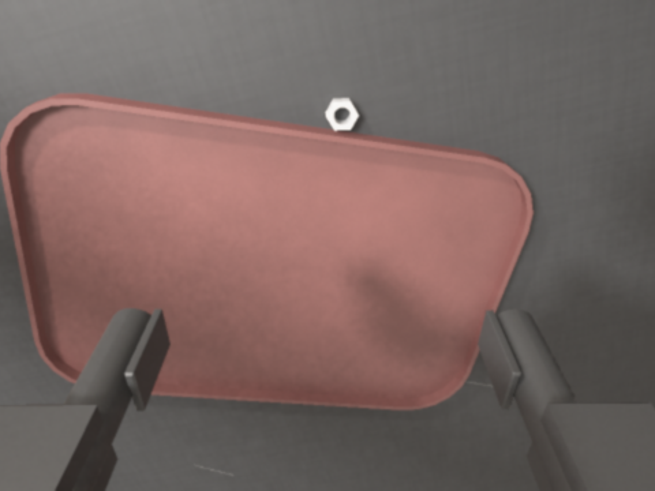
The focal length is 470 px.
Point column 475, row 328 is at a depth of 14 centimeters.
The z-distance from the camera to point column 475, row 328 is 14 centimeters.
